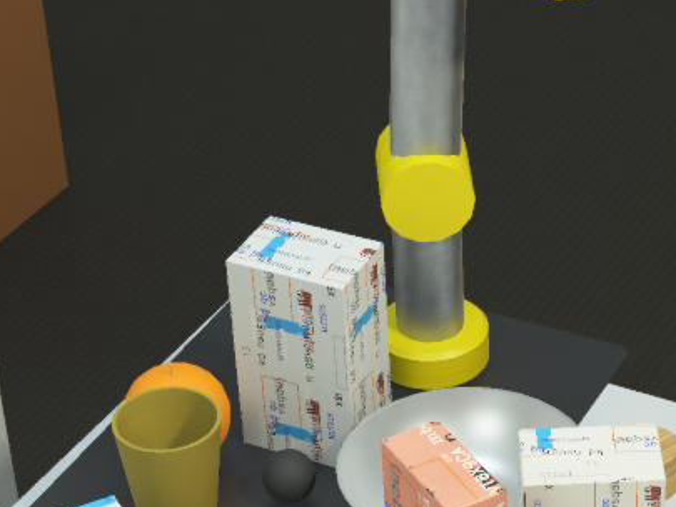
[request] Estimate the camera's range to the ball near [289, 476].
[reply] about 1.74 m
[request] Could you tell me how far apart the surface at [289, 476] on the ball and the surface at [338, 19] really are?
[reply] about 2.38 m
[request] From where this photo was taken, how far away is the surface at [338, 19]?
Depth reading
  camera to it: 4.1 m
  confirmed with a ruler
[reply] 4.1 m
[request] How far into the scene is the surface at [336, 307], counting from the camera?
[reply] about 1.73 m
